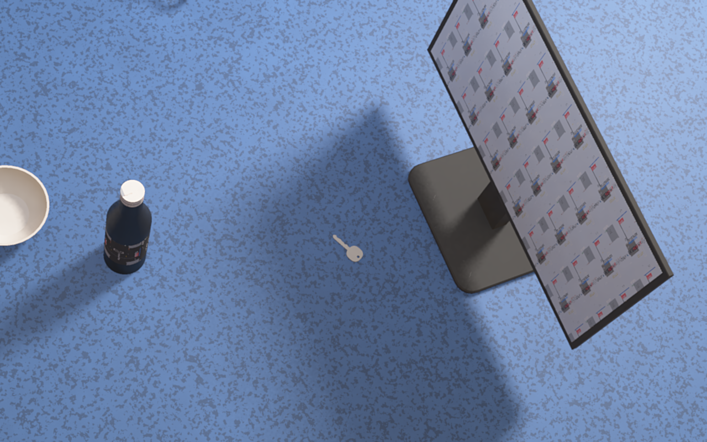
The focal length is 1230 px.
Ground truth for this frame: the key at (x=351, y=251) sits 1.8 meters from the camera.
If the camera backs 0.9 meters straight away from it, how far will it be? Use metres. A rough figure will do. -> 2.7
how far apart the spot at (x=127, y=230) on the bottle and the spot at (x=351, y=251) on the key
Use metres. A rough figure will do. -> 0.4
